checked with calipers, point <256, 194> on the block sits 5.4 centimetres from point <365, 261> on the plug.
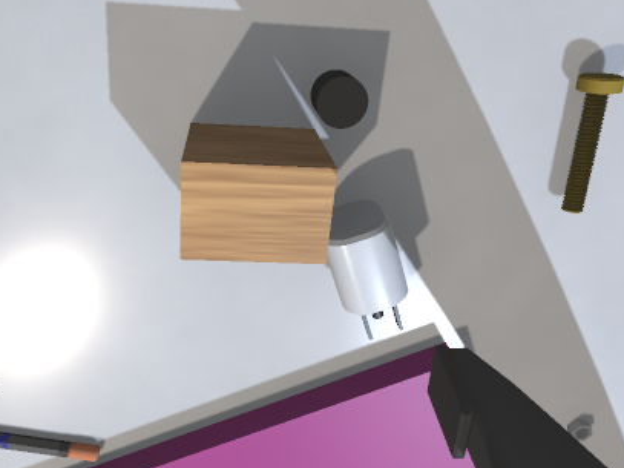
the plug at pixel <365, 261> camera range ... 20.8 centimetres
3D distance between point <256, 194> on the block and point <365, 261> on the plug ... 5.4 centimetres
